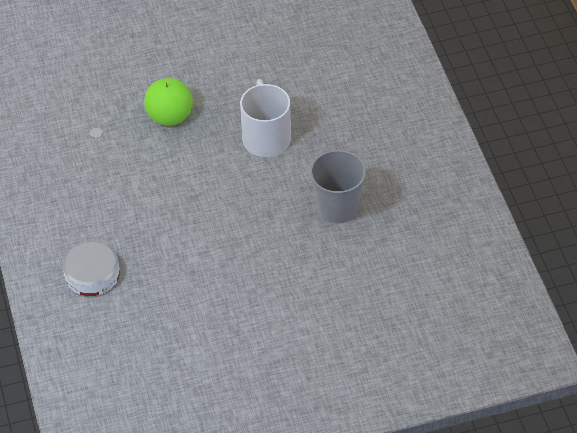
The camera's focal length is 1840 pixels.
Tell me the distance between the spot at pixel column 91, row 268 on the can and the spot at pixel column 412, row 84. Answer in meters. around 0.65 m
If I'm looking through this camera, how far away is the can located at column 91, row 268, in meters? around 2.82 m
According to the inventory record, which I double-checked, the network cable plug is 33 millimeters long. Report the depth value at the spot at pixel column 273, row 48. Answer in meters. around 3.15 m
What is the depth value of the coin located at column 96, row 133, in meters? around 3.04 m
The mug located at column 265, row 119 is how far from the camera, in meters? around 3.05 m
